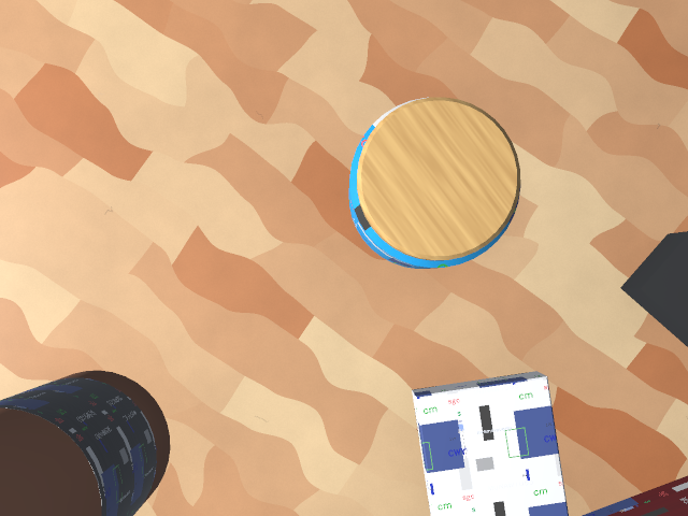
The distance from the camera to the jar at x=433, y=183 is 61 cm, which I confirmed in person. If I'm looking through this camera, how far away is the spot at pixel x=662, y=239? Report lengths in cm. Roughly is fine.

76 cm from the camera.

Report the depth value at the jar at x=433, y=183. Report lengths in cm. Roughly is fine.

No need to estimate: it's 61 cm.

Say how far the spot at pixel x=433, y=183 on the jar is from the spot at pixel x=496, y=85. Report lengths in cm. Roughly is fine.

Straight line: 19 cm.

